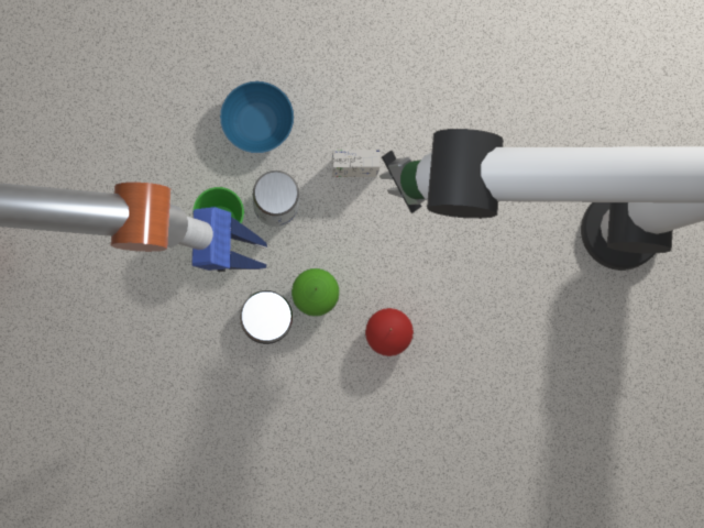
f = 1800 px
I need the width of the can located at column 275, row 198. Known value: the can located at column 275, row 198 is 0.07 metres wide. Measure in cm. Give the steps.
Actual span ≈ 7.0 cm (from the question)
There's nothing to calculate: the width is 7.0 cm.
